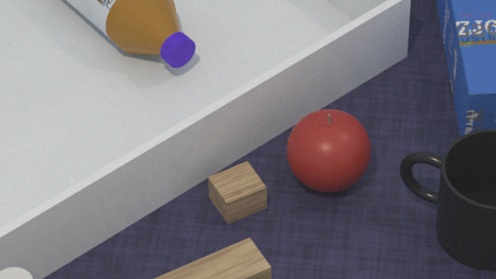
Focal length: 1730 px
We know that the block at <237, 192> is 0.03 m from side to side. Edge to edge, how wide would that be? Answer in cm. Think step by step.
True span = 3.0 cm, as given
There's nothing to calculate: the width is 3.0 cm.
